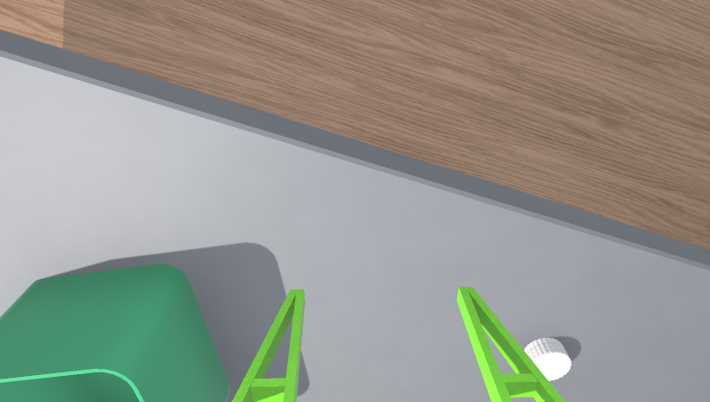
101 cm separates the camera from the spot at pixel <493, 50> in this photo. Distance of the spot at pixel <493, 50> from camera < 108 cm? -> Yes.
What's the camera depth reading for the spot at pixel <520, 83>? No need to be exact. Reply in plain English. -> Depth: 105 cm.
